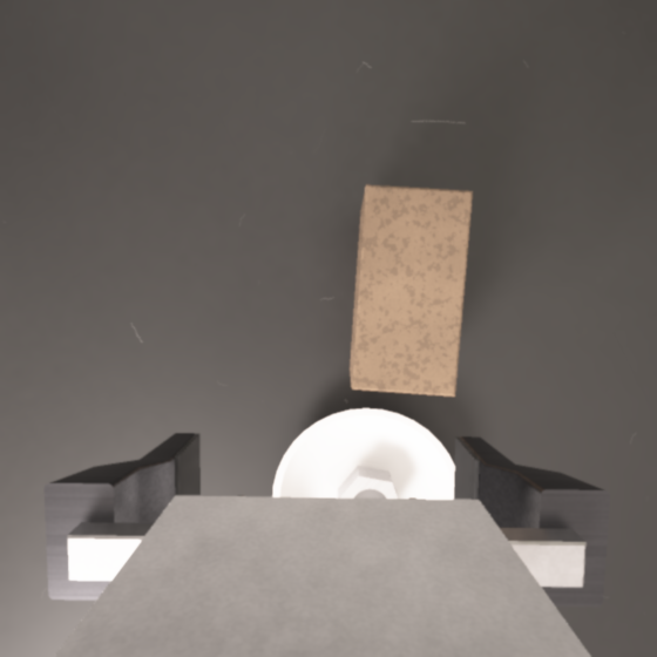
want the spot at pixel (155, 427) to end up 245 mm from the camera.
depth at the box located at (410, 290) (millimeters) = 160
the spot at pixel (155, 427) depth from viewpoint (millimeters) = 216
